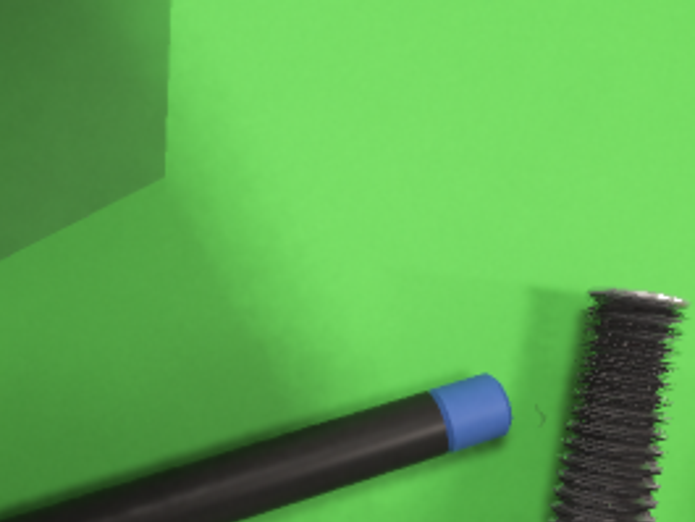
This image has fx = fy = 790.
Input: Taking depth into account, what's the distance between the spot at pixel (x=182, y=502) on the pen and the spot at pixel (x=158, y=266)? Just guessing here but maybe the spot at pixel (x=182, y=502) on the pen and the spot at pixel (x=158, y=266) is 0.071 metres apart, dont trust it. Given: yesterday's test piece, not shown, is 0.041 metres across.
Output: It comes to 0.034 metres.
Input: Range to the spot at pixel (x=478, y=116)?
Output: The camera is 0.13 metres from the spot at pixel (x=478, y=116).
